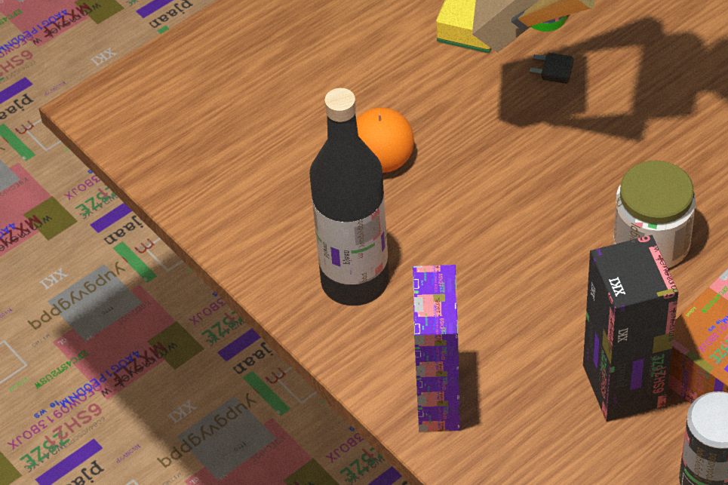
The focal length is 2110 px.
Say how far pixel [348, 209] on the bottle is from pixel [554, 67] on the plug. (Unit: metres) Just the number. 0.44
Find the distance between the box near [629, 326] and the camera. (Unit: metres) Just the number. 2.1
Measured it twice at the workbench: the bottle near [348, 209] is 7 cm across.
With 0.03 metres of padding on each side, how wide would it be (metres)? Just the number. 0.13
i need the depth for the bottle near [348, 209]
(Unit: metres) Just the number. 2.08
